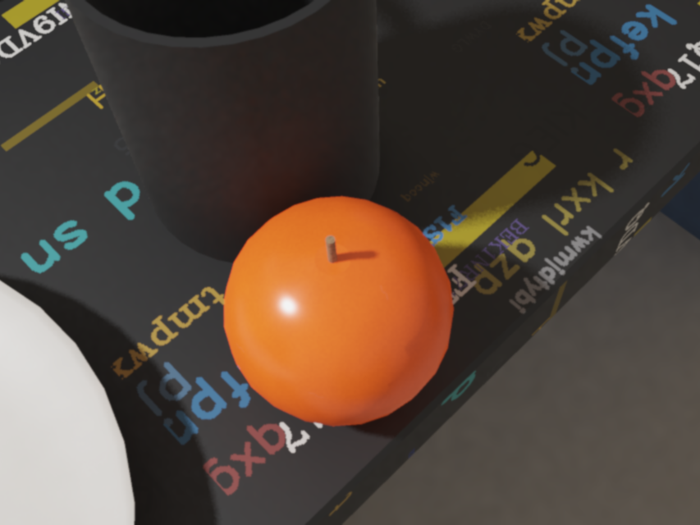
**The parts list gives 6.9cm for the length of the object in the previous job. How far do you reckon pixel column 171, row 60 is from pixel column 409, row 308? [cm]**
around 9cm

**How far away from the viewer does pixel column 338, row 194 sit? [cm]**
around 29cm

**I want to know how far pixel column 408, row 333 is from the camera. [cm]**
around 24cm

